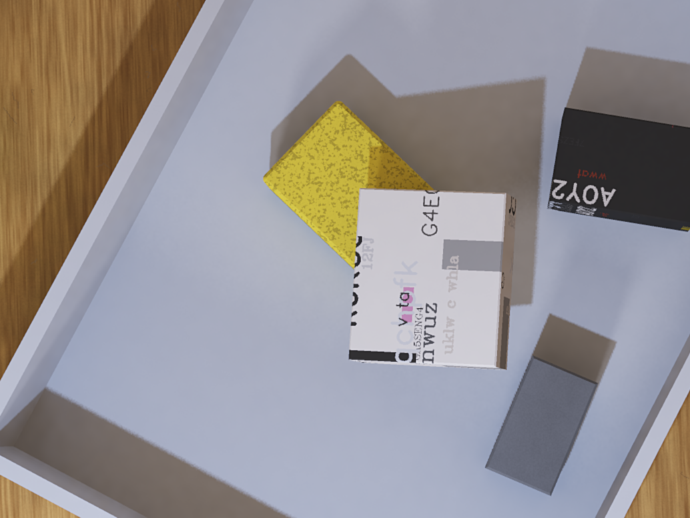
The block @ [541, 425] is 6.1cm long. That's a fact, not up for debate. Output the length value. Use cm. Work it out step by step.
Physical size = 6.1 cm (given)
So the length is 6.1 cm.
